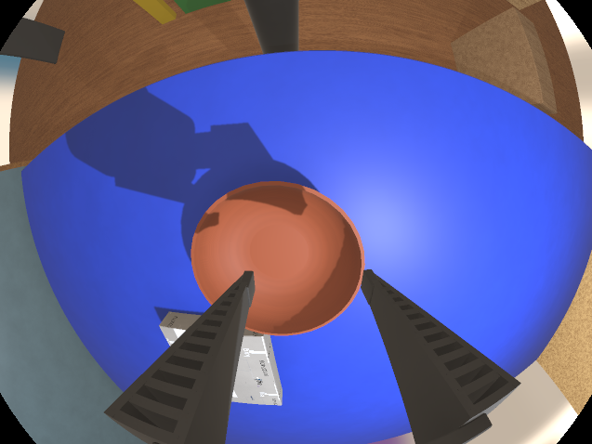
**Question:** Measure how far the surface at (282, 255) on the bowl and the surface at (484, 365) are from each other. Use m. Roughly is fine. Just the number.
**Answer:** 0.19

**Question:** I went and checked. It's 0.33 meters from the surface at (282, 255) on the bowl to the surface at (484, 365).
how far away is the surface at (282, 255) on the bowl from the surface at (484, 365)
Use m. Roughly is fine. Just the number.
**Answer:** 0.33

